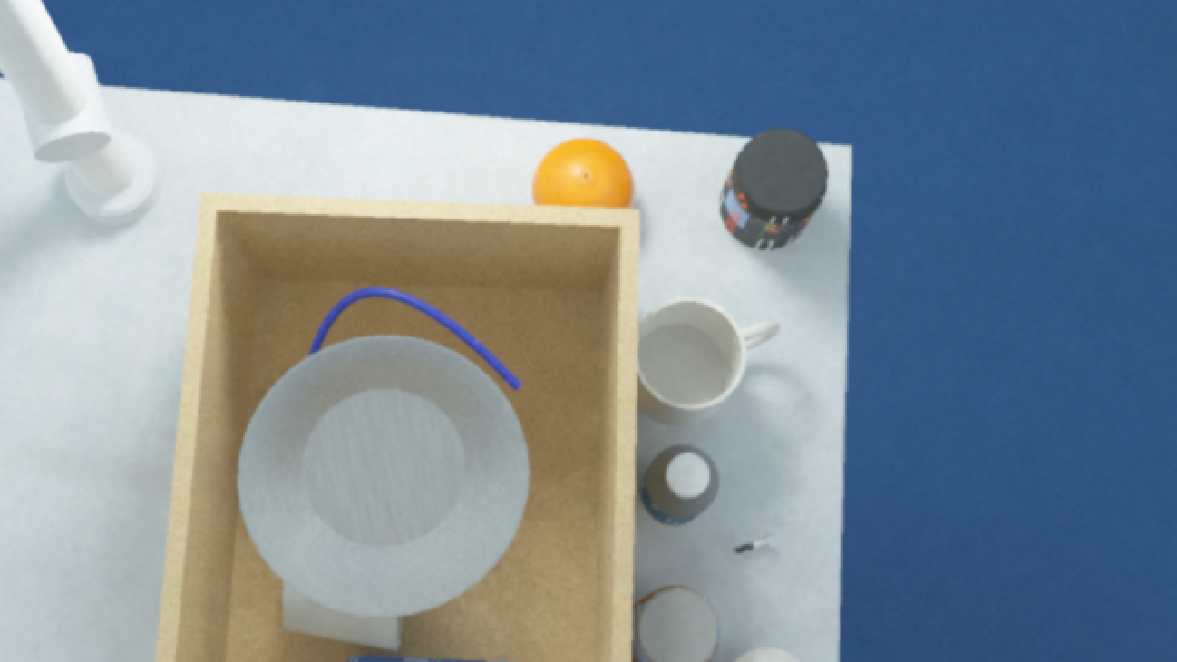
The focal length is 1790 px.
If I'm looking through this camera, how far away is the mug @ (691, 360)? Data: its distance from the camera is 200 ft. That 200 ft doesn't fit this picture. I'd estimate 4.6 ft.
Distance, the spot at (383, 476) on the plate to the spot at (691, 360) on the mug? 1 ft
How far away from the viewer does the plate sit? 4.1 ft
